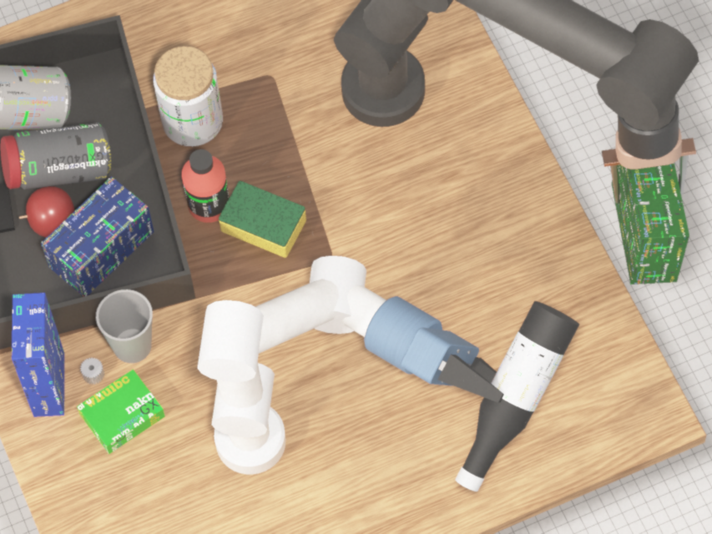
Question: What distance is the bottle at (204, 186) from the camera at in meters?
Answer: 3.24

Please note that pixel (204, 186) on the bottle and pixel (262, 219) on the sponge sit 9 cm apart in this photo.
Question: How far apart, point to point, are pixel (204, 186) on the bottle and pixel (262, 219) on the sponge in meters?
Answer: 0.09

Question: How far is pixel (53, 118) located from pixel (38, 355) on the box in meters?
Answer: 0.37

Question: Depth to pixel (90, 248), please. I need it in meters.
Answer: 3.14

